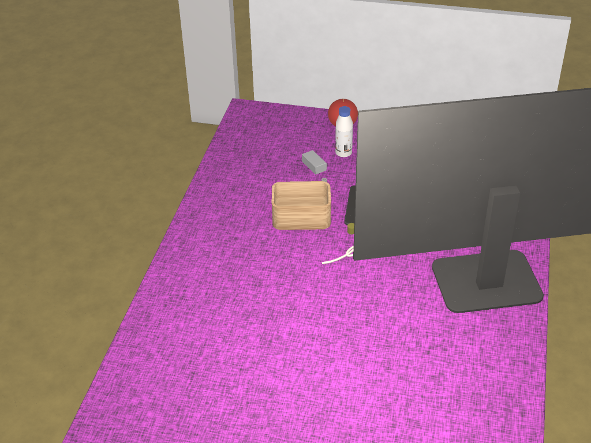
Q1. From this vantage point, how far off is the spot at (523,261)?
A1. 2.13 meters

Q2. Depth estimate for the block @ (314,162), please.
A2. 2.4 meters

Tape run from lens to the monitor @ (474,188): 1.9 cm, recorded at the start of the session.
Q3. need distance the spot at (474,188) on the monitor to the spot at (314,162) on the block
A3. 0.6 meters

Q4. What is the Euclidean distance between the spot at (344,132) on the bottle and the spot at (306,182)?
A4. 0.22 meters

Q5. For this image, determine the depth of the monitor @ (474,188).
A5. I think there's been a mix-up: it looks like 1.9 meters, not 1.9 cm.

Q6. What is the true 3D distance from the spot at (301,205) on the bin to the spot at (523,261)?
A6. 0.55 meters

